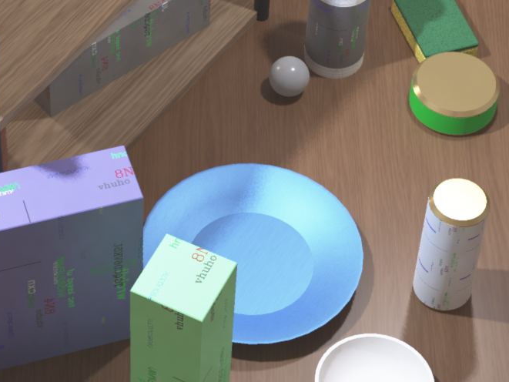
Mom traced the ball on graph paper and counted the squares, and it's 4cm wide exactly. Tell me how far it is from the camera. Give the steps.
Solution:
Physical size = 4.0 cm (given)
Edges: (269, 76), (309, 76)
Size in pixels = 309 - 269 = 40 px
Focal length ≈ 1970 px
Distance = focal length · physical size / size in pixels = 1970 · 4.0 / 40 = 197.0 cm
